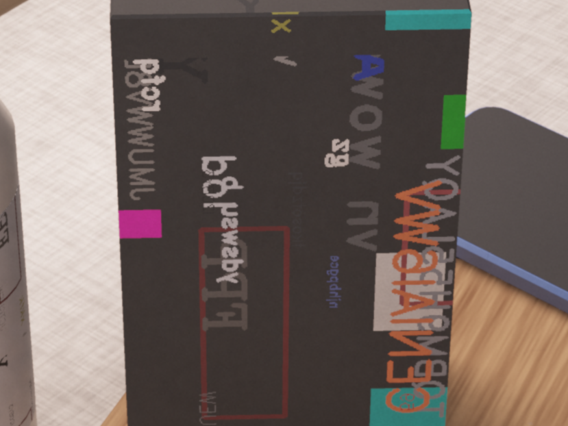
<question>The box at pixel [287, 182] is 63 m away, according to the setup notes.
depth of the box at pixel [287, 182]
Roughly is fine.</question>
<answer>It looks closer to 63 centimeters, so I'd double-check that 63 m.</answer>
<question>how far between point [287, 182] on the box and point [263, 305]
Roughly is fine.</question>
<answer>4 centimeters</answer>
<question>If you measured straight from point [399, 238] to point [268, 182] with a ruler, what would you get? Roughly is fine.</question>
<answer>4 centimeters</answer>
